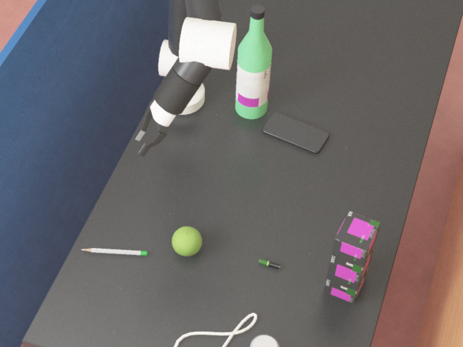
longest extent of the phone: 0.15 metres
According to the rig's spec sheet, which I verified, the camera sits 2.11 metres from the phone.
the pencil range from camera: 1.91 metres
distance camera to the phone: 2.11 metres
